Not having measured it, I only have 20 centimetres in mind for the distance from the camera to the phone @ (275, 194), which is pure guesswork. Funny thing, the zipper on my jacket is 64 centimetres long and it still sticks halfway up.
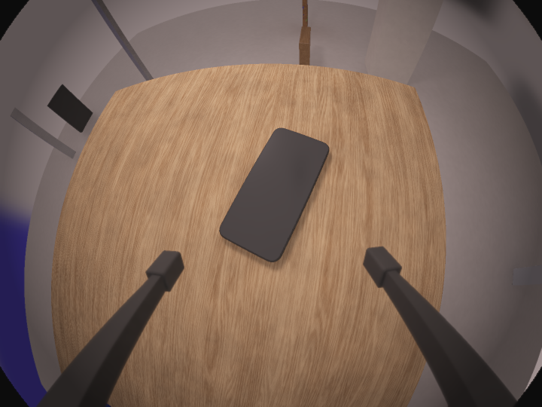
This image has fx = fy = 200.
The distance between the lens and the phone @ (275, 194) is 21.6 centimetres.
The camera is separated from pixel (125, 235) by 23.1 centimetres.
